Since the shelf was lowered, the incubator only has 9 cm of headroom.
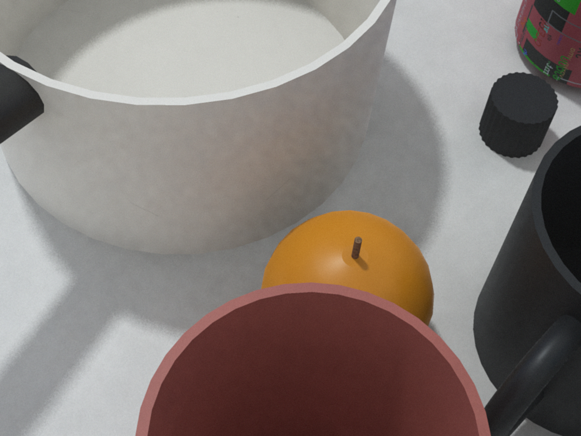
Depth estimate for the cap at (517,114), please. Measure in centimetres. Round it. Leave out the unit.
38
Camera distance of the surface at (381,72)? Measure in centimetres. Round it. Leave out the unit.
42
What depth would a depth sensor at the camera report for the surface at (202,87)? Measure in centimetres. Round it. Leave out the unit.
41
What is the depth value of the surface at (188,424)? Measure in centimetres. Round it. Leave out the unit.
26
